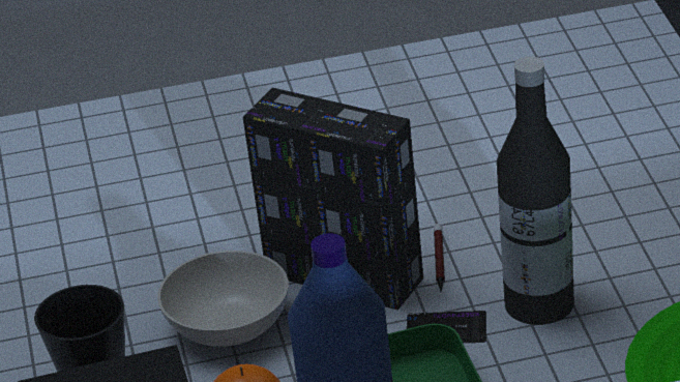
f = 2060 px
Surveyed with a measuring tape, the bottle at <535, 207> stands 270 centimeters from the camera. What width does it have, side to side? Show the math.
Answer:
Distance ≈ 270.0 cm (from the question)
Edges: (497, 192), (571, 189)
Size in pixels = √((571 − 497)² + (192 − 189)²) = 74 px
Actual size = distance × size in pixels ÷ focal length = 270.0 × 74 ÷ 2060 = 9.7 cm
